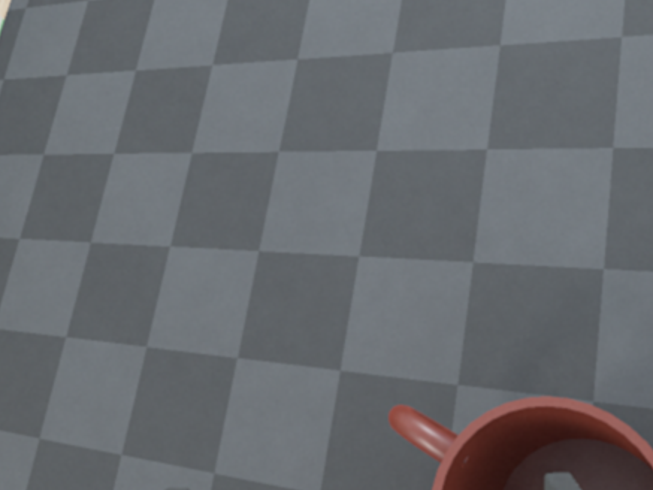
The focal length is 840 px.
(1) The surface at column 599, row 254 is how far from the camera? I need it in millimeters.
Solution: 375 millimeters.
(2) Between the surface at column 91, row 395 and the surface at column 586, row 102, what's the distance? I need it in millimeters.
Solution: 298 millimeters.
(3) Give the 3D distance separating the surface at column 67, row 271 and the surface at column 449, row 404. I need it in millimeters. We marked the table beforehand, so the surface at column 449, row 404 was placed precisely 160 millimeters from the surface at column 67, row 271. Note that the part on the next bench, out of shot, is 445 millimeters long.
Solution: 160 millimeters.
